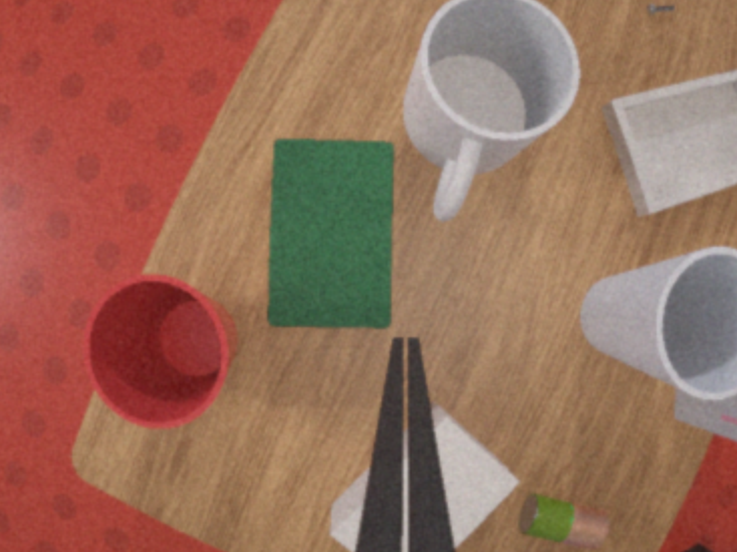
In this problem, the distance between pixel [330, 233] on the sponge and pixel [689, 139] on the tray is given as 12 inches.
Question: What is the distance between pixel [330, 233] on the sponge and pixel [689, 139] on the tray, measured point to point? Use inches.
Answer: 12 inches

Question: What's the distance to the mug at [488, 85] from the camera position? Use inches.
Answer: about 17.4 inches

